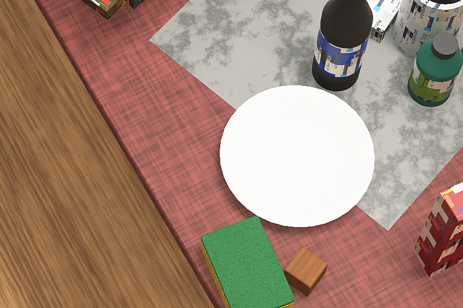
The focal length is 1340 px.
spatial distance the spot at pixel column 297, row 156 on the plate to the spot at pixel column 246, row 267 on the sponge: 0.6 feet
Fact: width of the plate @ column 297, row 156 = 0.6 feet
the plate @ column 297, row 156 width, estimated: 0.6 feet
